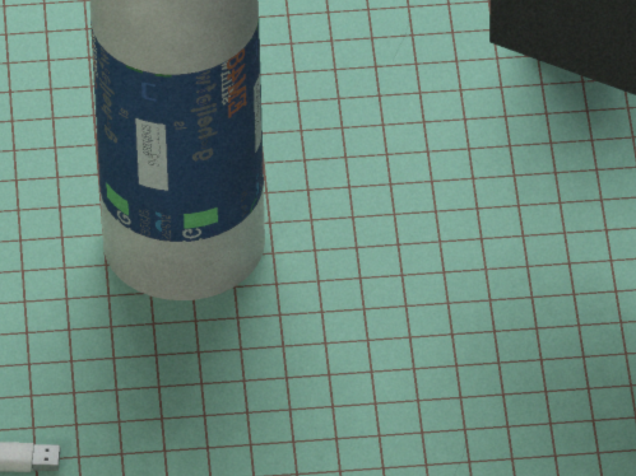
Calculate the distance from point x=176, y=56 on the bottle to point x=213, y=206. 0.1 m
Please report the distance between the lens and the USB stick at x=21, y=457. 2.83 m
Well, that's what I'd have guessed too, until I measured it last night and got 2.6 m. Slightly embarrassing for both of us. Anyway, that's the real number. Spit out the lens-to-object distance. 2.6 m
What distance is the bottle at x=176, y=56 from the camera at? 2.56 m
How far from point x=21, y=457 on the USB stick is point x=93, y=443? 0.03 m
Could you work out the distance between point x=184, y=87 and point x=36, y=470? 0.17 m
